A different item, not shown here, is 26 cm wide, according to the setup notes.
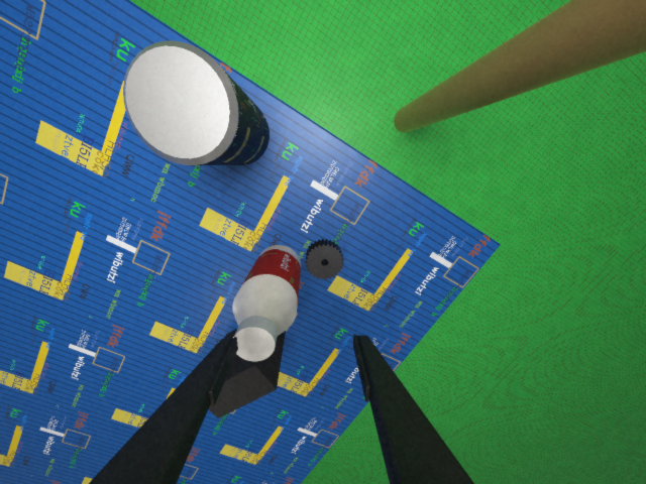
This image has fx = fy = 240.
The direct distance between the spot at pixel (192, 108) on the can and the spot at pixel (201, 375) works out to 14 cm.
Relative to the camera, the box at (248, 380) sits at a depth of 24 cm.
